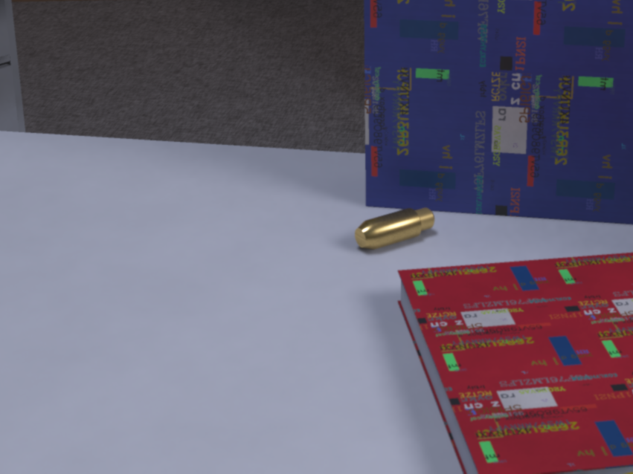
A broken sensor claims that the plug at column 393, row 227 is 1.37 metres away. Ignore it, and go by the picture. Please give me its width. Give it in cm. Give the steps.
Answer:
Depth ≈ 97.6 cm
Opposite edges: (390, 213), (398, 241)
Apparent span = √((398 - 390)² + (241 - 213)²) = 29 px
Focal length ≈ 1560 px
Physical span = depth · apparent span / focal length = 97.6 · 29 / 1560 = 1.8 cm
